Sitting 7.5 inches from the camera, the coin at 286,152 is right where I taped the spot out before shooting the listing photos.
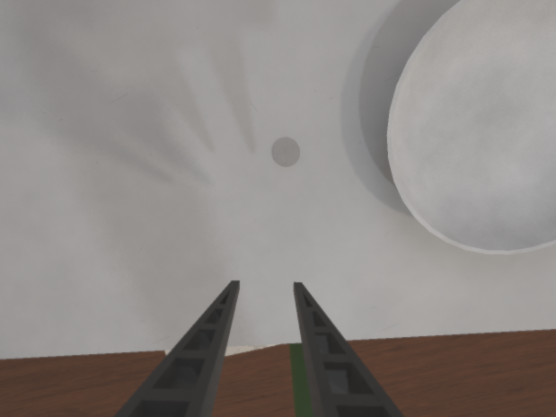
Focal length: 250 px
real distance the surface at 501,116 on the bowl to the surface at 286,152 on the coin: 6.3 inches
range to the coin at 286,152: 7.5 inches
